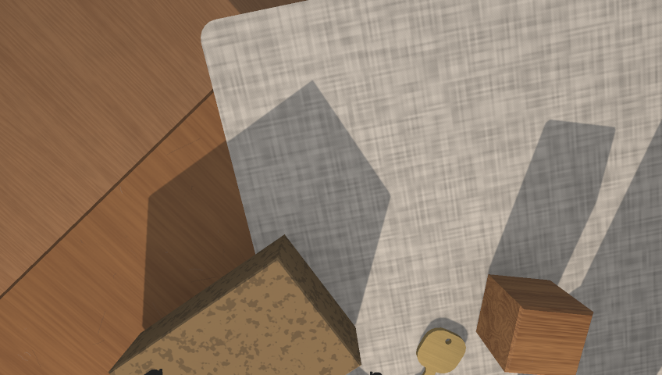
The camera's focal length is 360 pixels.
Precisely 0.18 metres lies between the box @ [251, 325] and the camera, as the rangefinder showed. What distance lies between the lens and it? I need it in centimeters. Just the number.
18
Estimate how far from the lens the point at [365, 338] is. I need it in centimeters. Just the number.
22.3
